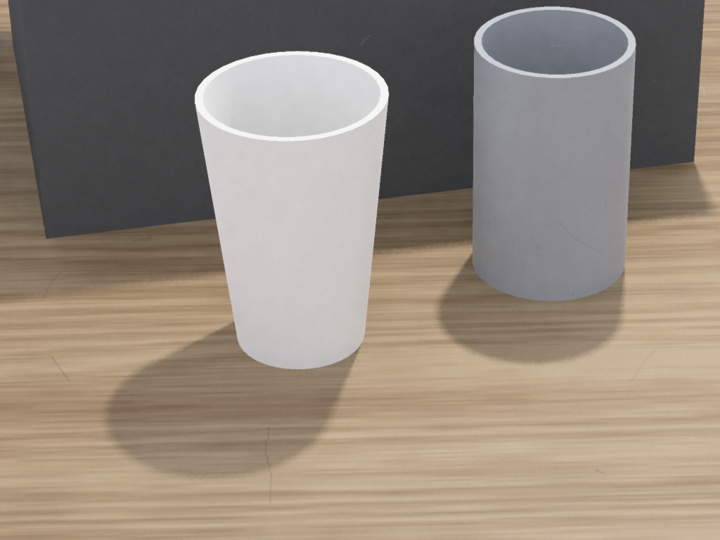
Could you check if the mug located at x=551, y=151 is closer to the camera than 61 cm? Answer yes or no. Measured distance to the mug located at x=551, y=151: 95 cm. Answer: no
